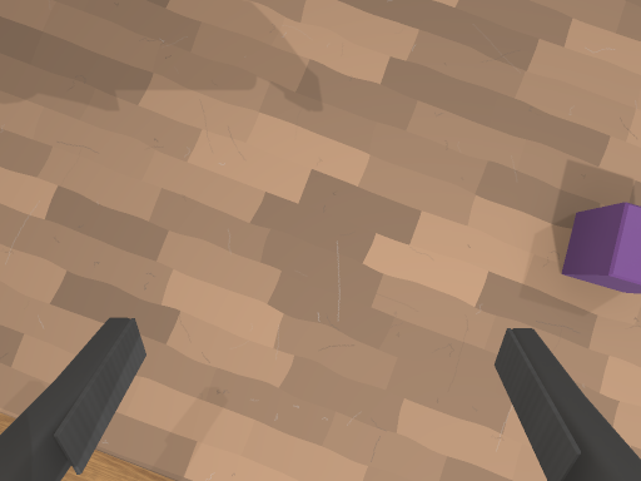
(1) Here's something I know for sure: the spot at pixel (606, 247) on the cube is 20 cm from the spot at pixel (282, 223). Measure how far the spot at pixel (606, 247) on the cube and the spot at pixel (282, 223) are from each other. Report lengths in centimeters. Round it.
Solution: 20 cm
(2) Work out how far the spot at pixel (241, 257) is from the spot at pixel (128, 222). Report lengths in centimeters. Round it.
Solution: 8 cm
